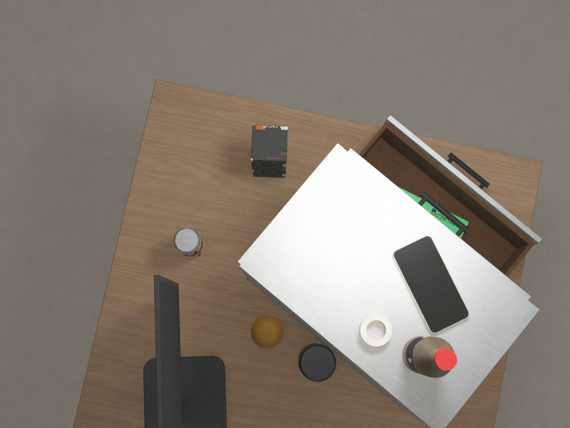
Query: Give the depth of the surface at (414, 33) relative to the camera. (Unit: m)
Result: About 3 m
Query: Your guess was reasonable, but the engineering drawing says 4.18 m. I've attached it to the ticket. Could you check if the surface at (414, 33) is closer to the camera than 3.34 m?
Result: No
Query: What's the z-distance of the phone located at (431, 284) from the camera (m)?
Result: About 2.12 m
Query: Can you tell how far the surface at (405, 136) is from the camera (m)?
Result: About 2.62 m
